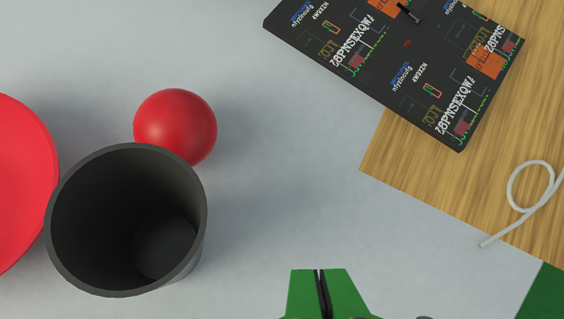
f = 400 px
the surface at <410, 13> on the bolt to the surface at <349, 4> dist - 5.5cm
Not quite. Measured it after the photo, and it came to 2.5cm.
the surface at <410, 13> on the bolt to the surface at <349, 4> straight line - 2.5cm
